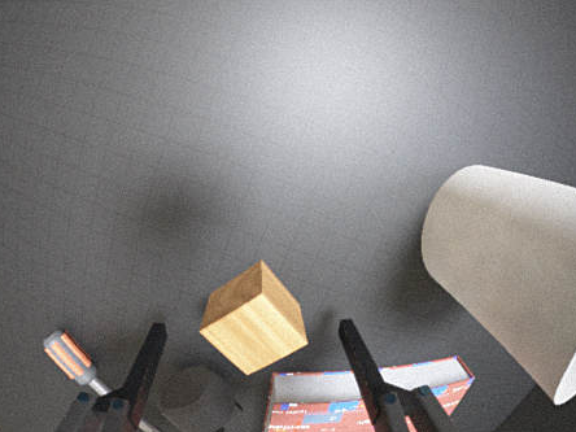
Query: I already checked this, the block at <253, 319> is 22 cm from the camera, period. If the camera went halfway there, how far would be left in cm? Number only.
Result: 11
